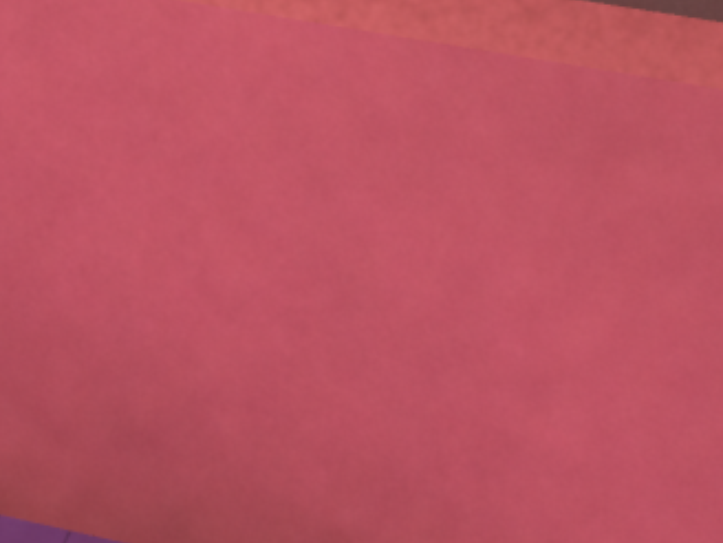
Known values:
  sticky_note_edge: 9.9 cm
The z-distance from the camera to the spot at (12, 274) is 78.3 cm.
